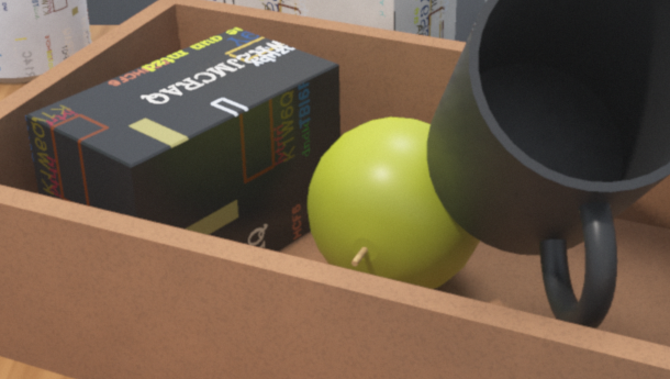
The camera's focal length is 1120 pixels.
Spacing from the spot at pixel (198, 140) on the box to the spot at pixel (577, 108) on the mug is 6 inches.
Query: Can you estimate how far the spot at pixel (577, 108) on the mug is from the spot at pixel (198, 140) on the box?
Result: The answer is 6 inches.
